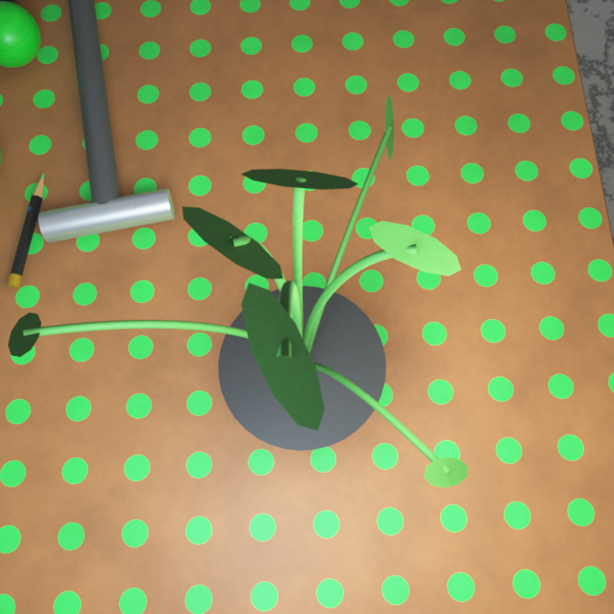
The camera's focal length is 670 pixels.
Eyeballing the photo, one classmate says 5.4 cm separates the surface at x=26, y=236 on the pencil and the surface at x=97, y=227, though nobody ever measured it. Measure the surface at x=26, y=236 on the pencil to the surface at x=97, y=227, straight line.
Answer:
~6.5 cm
